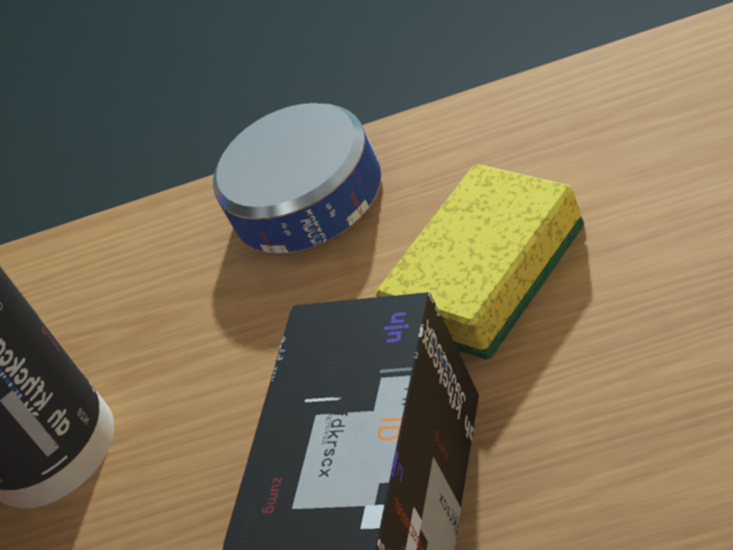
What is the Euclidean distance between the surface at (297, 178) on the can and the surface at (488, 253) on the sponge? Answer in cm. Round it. Approximately 12 cm.
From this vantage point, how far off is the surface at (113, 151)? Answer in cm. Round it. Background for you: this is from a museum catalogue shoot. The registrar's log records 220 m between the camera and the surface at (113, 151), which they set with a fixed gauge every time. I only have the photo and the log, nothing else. About 220 cm, going by the photo. Is 220 m a typo?
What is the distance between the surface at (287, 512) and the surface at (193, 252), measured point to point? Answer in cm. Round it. Approximately 27 cm.
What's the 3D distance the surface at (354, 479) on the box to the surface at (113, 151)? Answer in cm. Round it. Approximately 175 cm.
